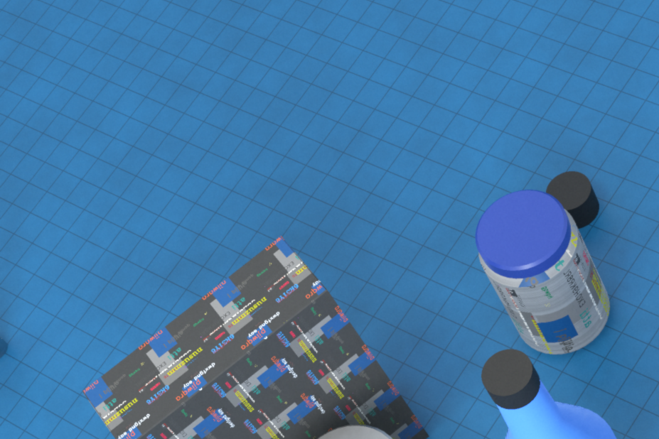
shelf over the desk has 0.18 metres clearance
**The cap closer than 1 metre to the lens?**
no

